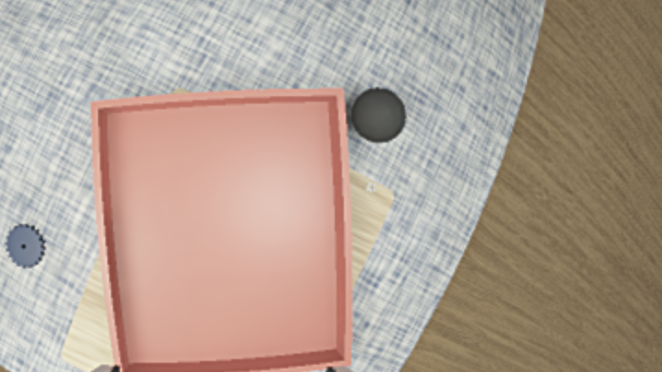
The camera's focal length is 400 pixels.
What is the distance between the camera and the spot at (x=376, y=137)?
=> 16.1 inches
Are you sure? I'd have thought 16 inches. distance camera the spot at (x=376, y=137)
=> 16.1 inches
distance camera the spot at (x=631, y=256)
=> 71.9 inches
